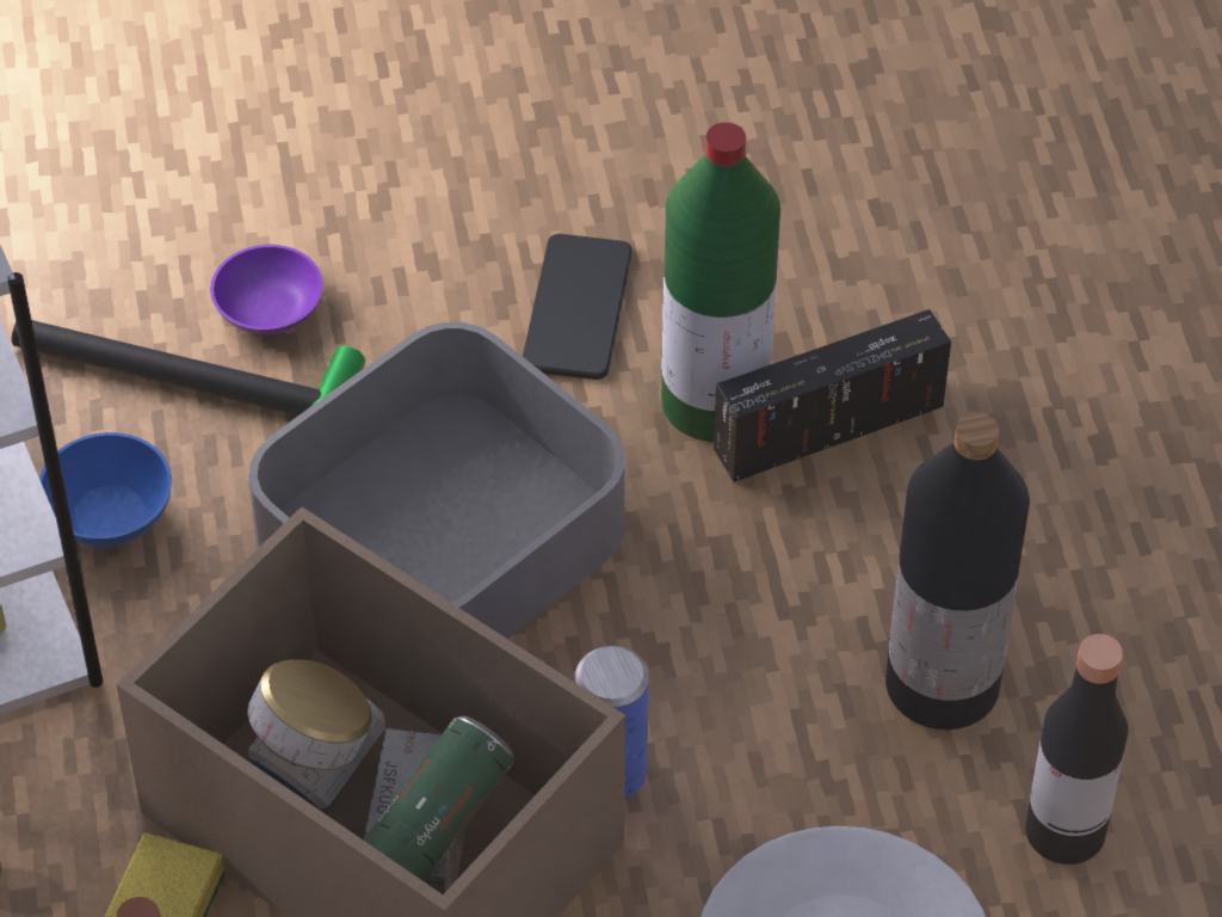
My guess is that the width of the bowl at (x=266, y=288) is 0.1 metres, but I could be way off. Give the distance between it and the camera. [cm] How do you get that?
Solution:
Actual span ~ 9.2 cm
Edge pixels: (210, 289), (321, 289)
Span in pixels = 321 - 210 = 111 px
Focal length ~ 3480 px
Distance from the camera = focal length * actual span / span in pixels = 3480 * 9.2 / 111 = 288.4 cm
